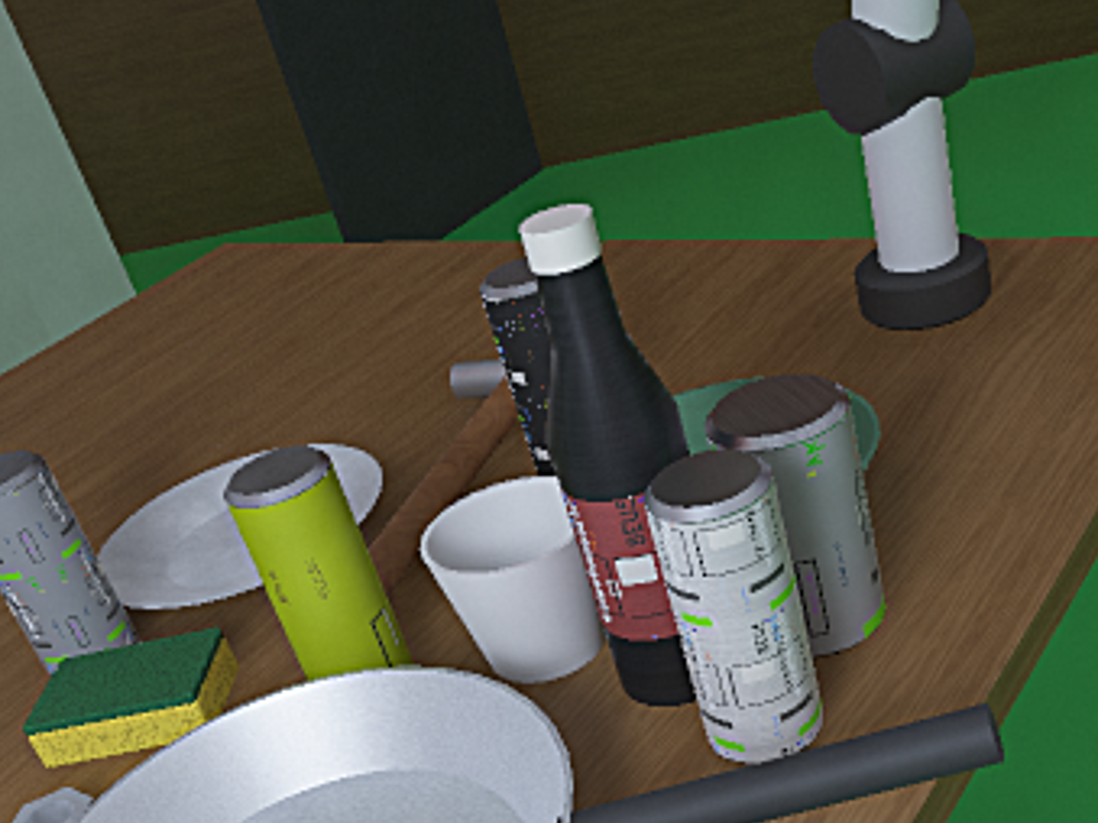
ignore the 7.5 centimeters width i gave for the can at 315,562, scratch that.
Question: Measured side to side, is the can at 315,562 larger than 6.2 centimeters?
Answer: No.

